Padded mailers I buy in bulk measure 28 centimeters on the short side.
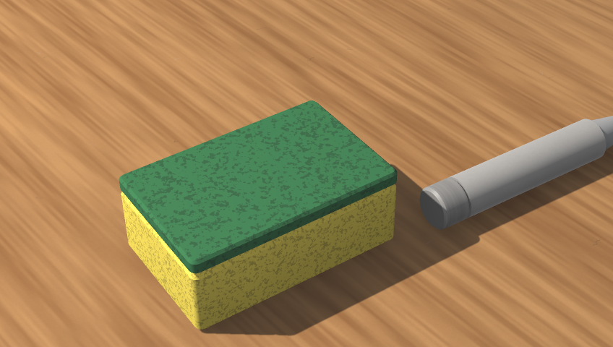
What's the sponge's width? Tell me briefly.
6 centimeters, roughly.

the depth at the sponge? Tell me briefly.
Approximately 38 centimeters.

